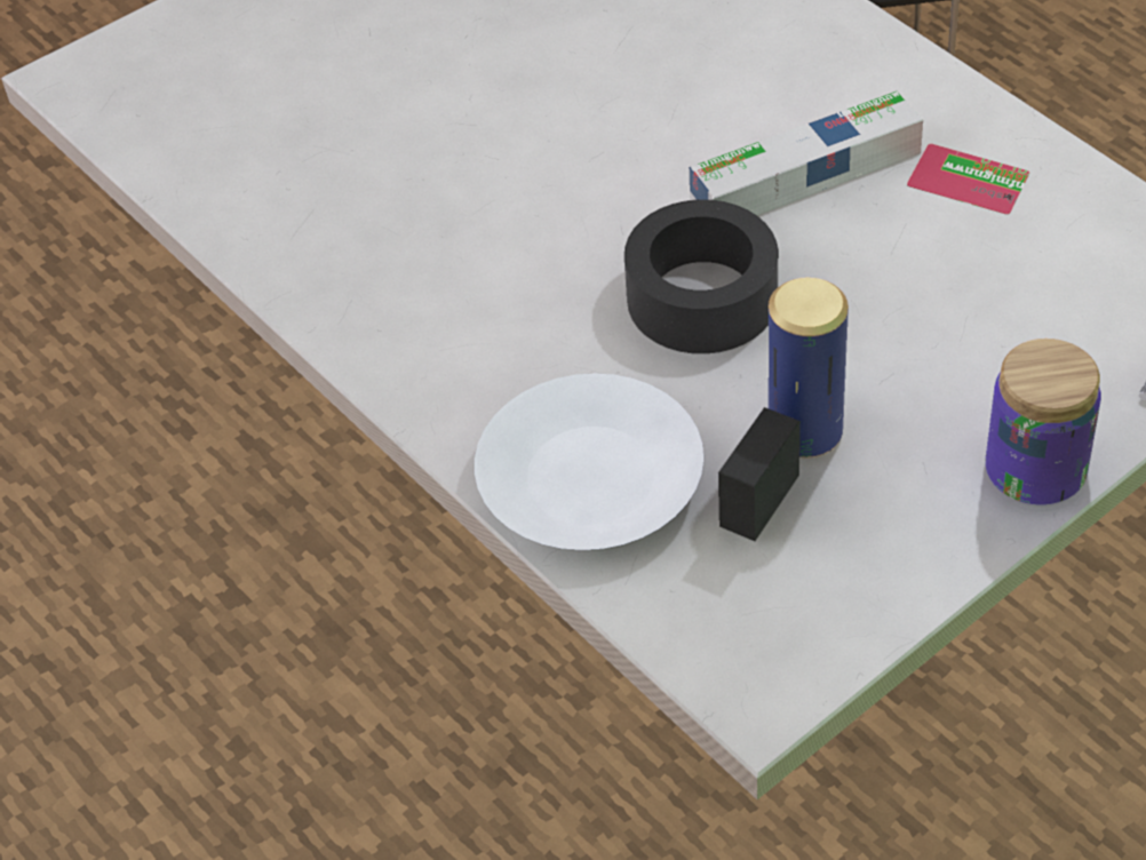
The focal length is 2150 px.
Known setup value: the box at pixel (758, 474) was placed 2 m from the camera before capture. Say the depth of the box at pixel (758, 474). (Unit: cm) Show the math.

Depth = 200.0 cm (from the question)
There's nothing to calculate: the depth is 200.0 cm.
